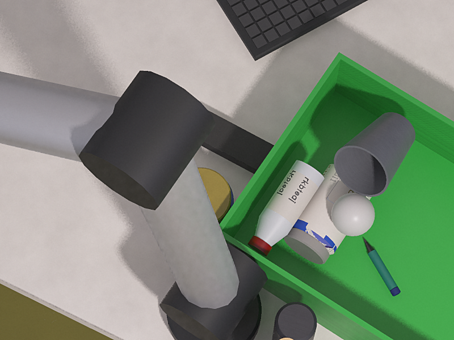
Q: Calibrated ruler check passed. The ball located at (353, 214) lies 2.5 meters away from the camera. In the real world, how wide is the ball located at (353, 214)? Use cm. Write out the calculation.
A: Depth: about 250.0 cm (your figure)
Edge pixels: (337, 199), (368, 229)
Size in the image = sqrt((368 - 337)^2 + (229 - 199)^2) = 43 px
Focal length: about 1610 px
Physical size = depth * size in the image / focal length = 250.0 * 43 / 1610 = 6.7 cm
